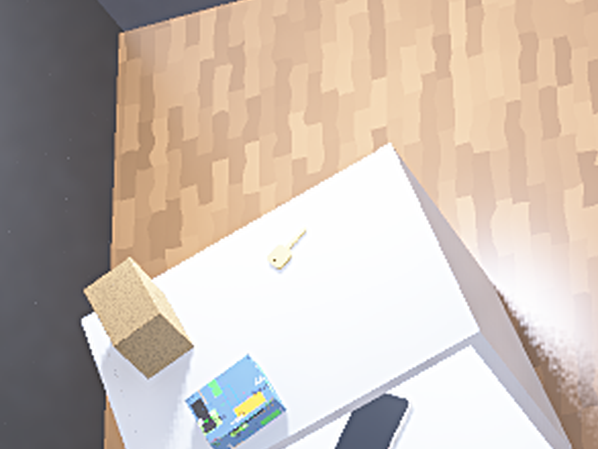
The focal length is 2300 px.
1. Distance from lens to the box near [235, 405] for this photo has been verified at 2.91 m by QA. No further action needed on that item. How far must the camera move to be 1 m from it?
1.91 m
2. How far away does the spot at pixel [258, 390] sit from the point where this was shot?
2.91 m
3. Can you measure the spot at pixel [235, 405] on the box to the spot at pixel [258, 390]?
0.03 m
